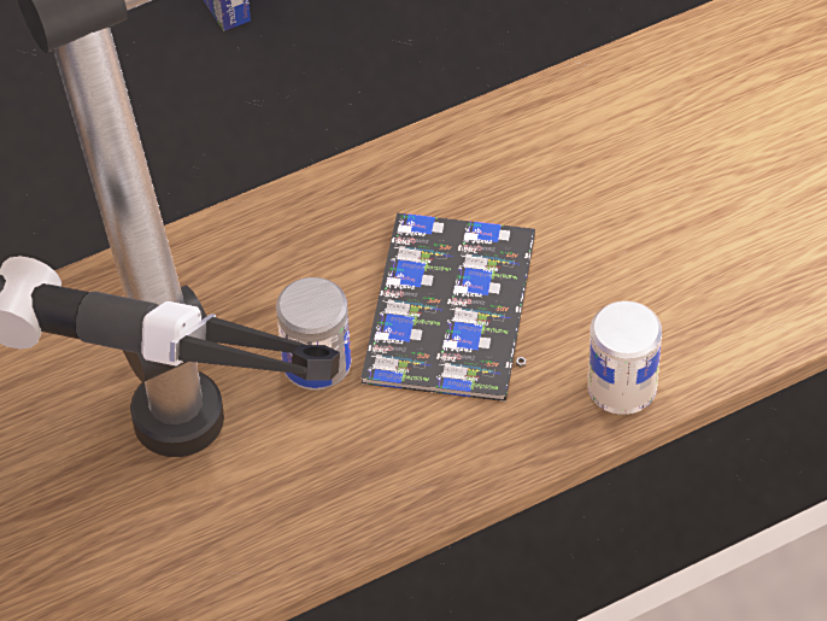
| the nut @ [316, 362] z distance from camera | 2.36 metres. |
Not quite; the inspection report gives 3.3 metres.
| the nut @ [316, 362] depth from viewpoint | 3.3 metres. |
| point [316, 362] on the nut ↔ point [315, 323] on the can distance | 0.45 metres. |
